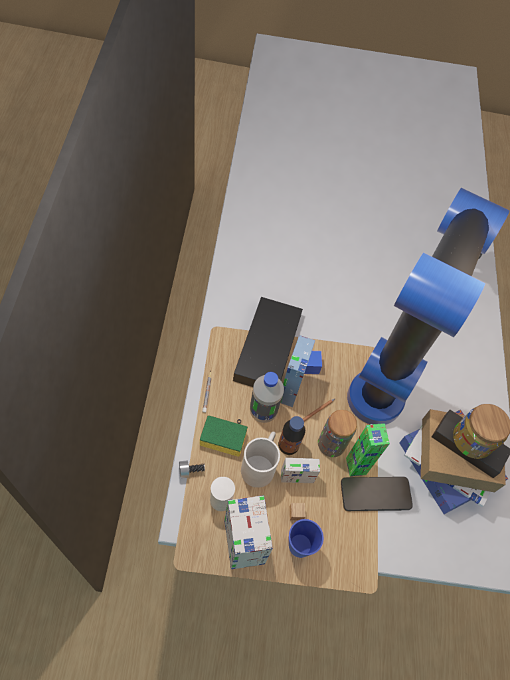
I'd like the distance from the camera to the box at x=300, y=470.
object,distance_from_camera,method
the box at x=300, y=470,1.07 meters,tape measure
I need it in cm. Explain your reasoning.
Distance: about 107.0 cm, as given
There's nothing to calculate: the depth is 107.0 cm.
